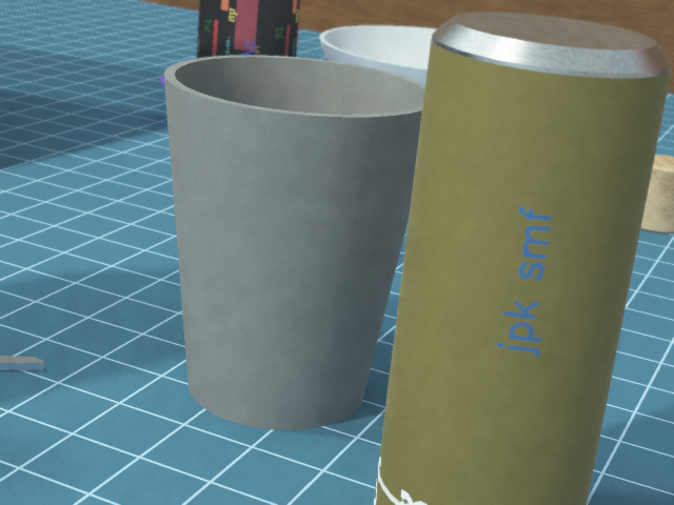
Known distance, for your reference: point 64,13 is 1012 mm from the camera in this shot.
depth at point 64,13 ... 1012 mm
